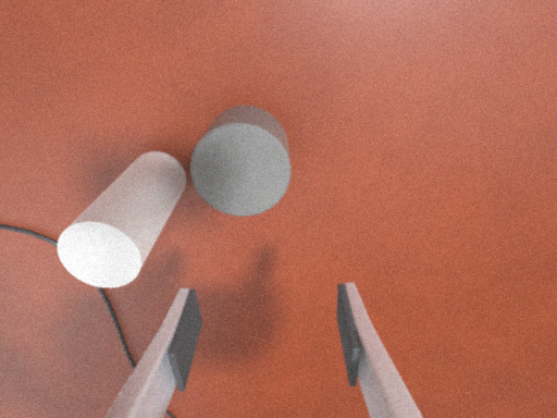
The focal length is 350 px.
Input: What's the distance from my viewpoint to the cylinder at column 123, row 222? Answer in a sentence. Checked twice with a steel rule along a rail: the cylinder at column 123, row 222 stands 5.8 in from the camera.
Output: No need to estimate: it's 5.8 in.
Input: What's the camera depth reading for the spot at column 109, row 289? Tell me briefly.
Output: Depth: 10.6 in.
